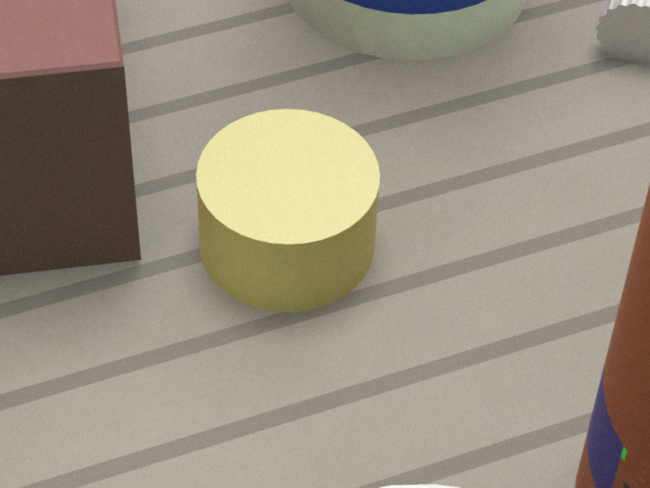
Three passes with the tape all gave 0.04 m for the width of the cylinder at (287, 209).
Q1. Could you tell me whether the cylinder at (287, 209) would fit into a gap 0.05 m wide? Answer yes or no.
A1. Yes

